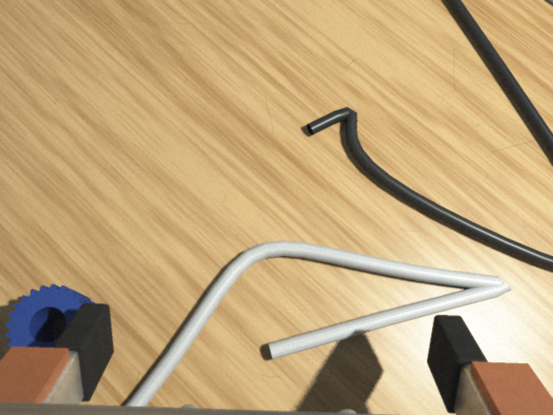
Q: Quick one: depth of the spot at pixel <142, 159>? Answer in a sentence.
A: The distance from the camera to the spot at pixel <142, 159> is 9 inches.
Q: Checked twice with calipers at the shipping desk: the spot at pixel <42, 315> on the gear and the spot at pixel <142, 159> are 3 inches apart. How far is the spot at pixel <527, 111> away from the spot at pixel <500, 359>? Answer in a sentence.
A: Measured in 3D, the distance from the spot at pixel <527, 111> to the spot at pixel <500, 359> is 5 inches.
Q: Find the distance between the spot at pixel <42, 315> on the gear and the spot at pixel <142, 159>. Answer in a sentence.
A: The segment joining the spot at pixel <42, 315> on the gear and the spot at pixel <142, 159> has a length of 3 inches.
